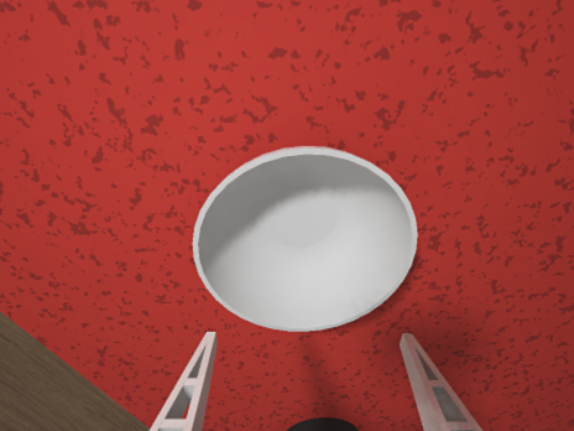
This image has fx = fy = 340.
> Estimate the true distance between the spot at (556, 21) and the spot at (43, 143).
~11.6in
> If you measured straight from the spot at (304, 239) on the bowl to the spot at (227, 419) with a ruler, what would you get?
~9.6in
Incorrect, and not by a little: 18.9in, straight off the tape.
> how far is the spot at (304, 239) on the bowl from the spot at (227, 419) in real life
18.9in
